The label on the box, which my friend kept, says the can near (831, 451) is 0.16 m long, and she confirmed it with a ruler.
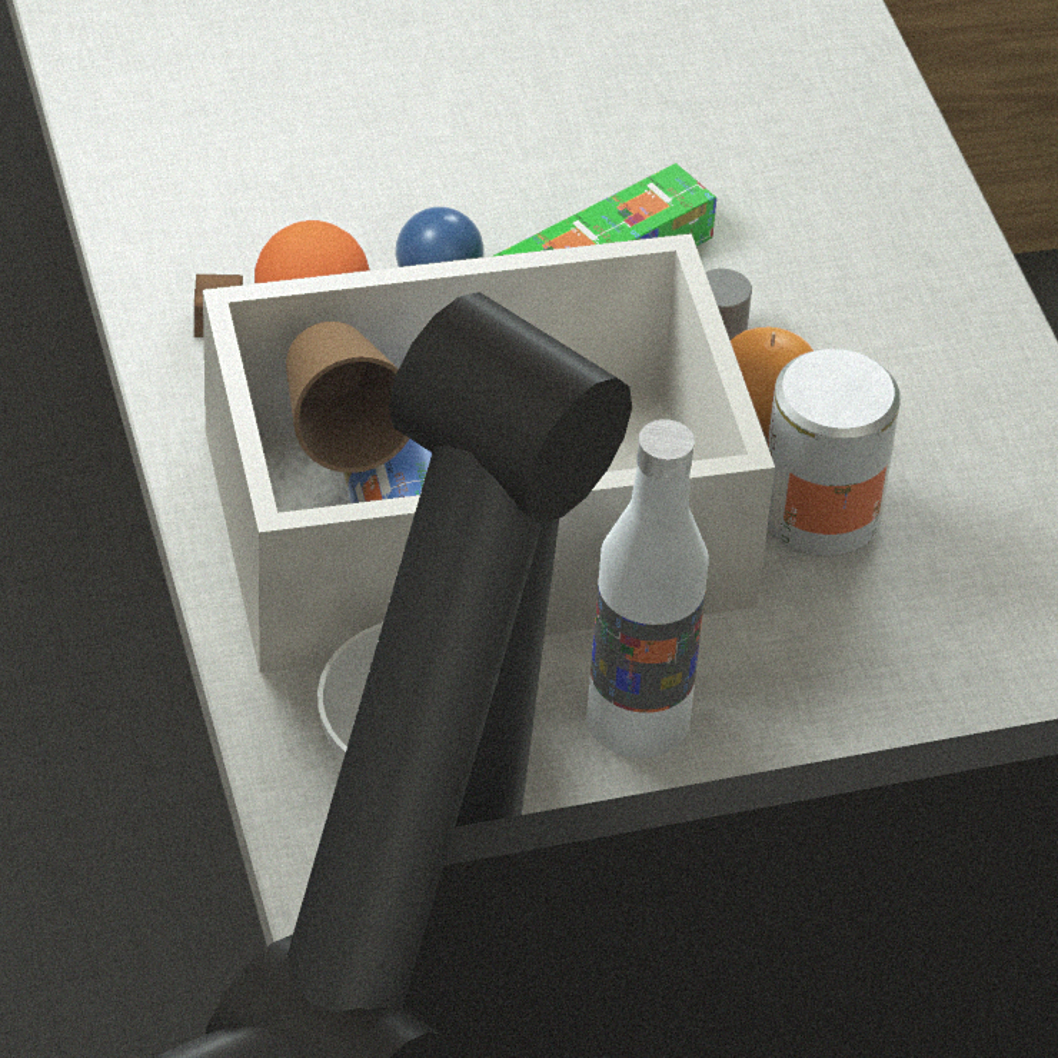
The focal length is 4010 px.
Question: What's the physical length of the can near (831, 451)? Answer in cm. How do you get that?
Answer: Actual span = 16.0 cm (from the question)
So the length is 16.0 cm.
